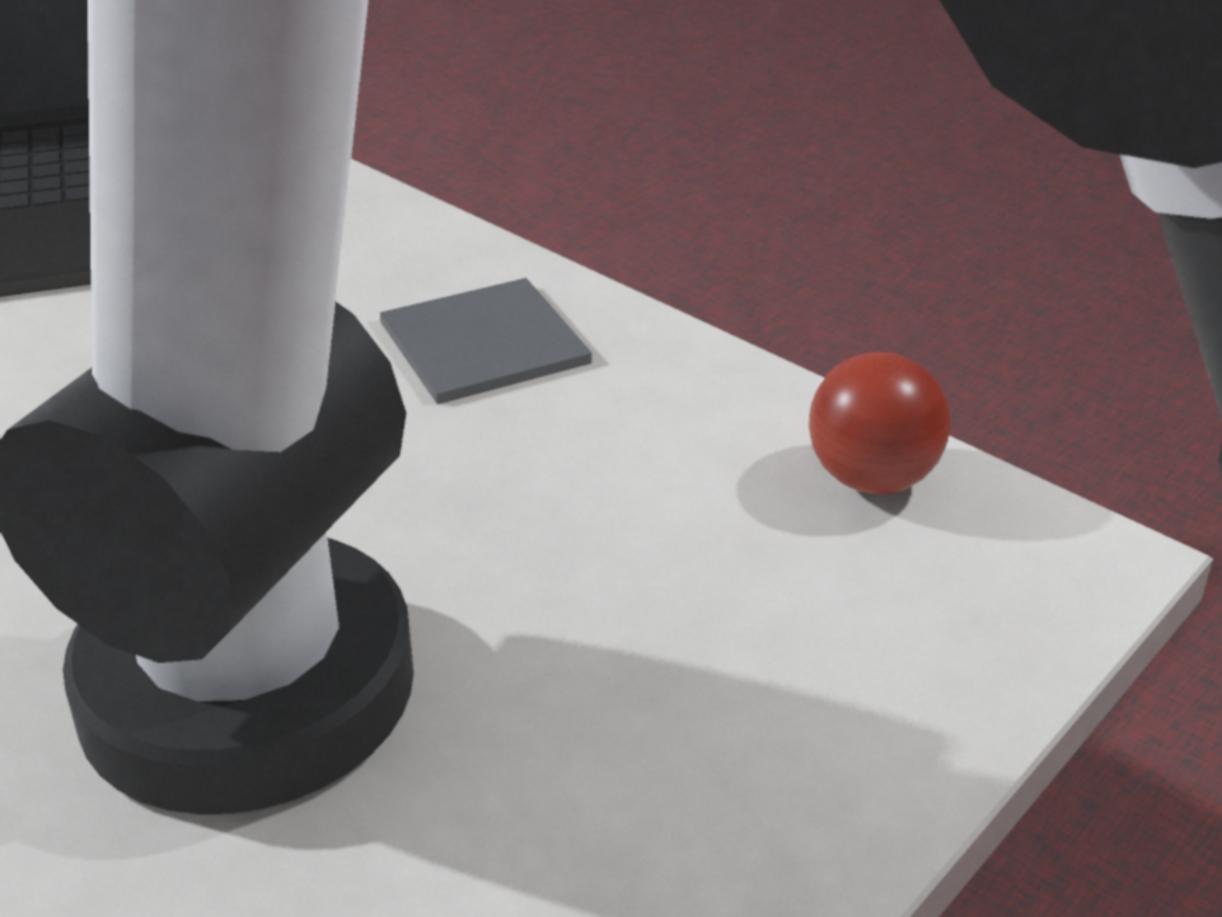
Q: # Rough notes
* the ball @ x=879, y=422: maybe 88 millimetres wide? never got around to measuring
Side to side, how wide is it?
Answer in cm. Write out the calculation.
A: Distance from the camera ≈ 74.1 cm
Opposite edges: (809, 422), (949, 422)
Span in the image = 949 - 809 = 140 px
Focal length ≈ 1560 px
Real span = distance from the camera · span in the image / focal length = 74.1 · 140 / 1560 = 6.7 cm
